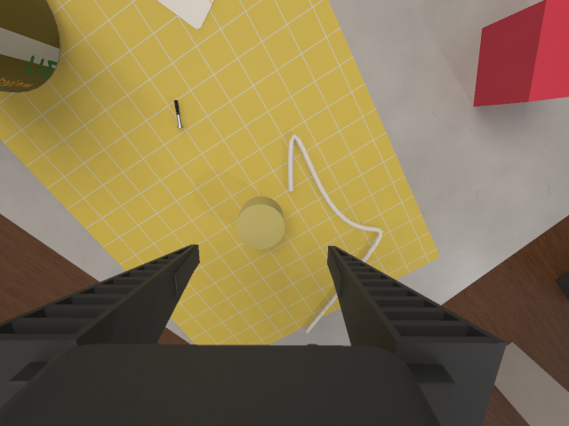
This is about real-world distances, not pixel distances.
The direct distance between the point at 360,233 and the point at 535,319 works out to 1647 mm.
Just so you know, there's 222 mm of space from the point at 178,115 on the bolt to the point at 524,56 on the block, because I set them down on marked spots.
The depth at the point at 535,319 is 1264 mm.
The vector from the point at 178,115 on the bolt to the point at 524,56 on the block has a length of 222 mm.
